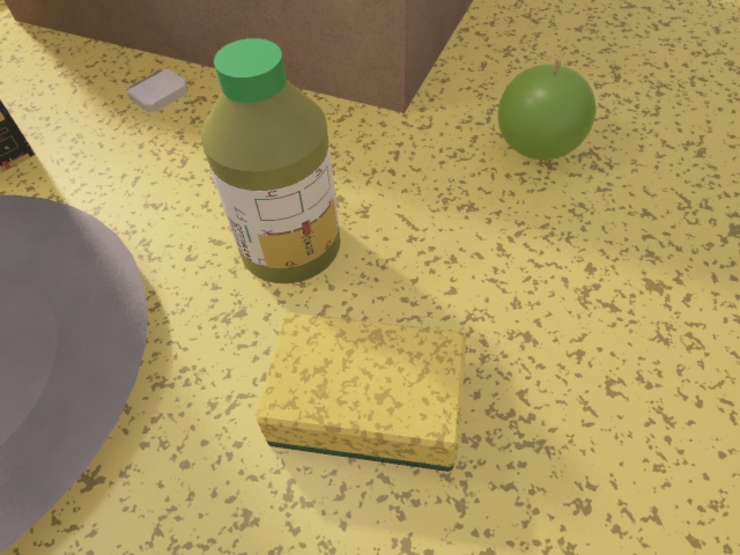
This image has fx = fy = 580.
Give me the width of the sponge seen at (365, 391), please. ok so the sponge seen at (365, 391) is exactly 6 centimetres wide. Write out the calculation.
True span = 6.0 cm, as given
No estimate is needed, so the answer is 6.0 cm.
